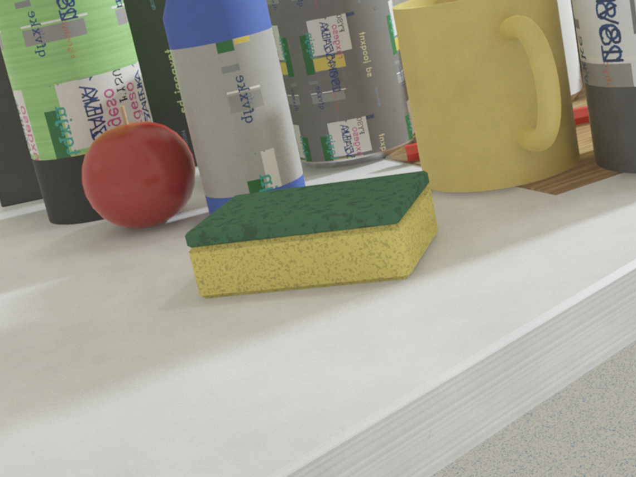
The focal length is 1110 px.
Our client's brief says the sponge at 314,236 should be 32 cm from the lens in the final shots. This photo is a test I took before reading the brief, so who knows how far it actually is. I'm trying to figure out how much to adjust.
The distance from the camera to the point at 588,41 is 50.4 cm.
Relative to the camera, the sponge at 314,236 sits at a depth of 43.3 cm.
